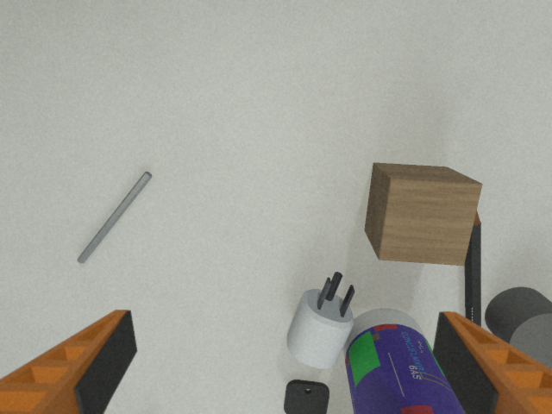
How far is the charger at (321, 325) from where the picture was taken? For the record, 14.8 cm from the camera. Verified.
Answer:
14.8 cm
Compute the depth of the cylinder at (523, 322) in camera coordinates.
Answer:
Around 14.8 cm
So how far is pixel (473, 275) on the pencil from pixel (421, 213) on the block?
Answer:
Around 5.6 cm
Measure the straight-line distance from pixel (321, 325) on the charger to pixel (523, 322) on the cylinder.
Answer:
Around 8.3 cm
